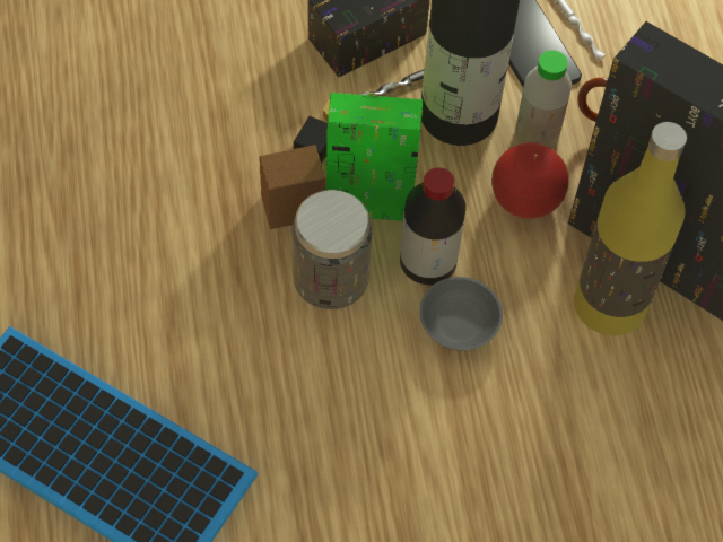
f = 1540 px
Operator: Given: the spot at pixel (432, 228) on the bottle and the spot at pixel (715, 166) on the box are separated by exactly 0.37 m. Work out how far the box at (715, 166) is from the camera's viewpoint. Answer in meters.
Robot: 1.89
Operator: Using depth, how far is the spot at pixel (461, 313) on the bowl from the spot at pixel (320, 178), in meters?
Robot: 0.27
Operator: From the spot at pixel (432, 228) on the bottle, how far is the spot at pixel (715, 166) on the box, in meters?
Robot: 0.37
